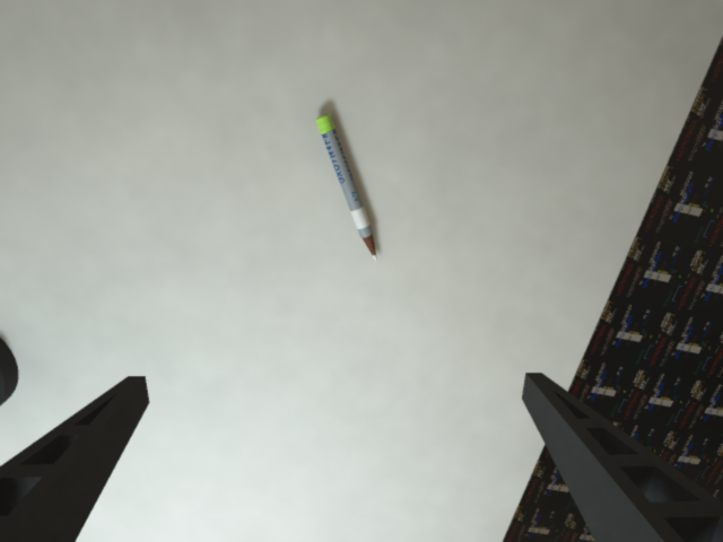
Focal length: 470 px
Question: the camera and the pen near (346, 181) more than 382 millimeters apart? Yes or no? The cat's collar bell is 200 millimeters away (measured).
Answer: No

